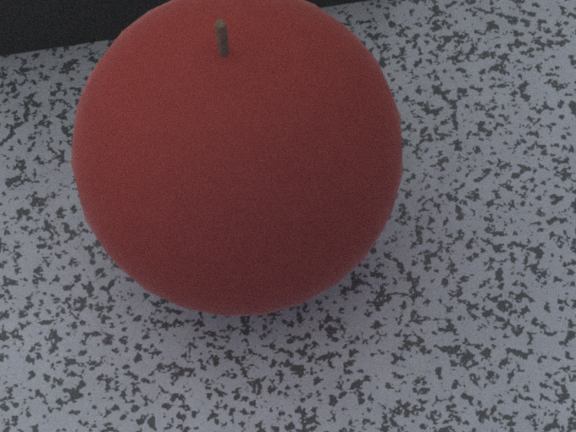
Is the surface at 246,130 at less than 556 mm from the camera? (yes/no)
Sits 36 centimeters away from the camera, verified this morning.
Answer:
yes
